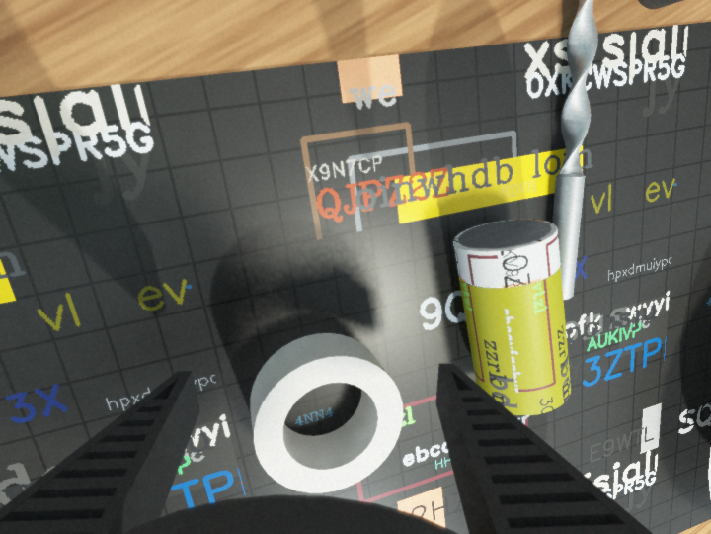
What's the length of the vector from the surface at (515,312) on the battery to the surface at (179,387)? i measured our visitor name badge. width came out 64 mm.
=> roughly 103 mm
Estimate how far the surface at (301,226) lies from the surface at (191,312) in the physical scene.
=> roughly 45 mm
